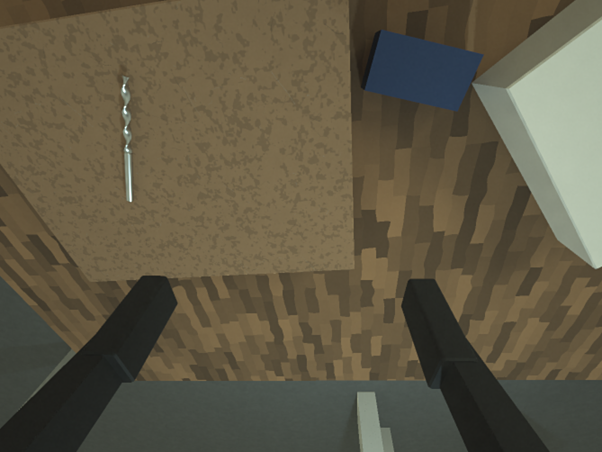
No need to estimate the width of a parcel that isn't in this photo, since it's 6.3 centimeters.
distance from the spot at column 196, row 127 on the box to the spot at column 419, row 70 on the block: 11.6 centimeters
